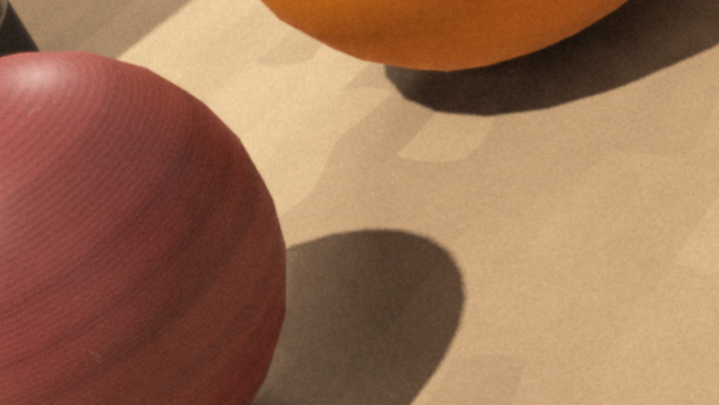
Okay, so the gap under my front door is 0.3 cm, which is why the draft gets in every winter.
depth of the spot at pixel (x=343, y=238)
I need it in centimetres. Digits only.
32.6

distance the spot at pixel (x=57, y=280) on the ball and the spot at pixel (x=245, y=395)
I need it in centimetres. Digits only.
3.2

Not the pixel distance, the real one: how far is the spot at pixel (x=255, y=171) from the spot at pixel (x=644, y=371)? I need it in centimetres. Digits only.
5.3

